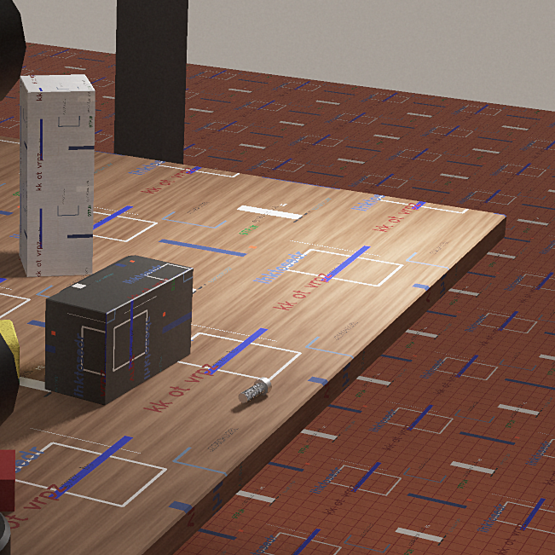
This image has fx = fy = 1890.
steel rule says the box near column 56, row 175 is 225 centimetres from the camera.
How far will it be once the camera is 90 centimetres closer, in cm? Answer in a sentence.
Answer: That comes to 135 centimetres.
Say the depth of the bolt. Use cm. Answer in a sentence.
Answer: The depth is 194 centimetres.
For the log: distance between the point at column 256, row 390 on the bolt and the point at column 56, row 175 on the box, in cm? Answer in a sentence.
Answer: I get 45 centimetres.
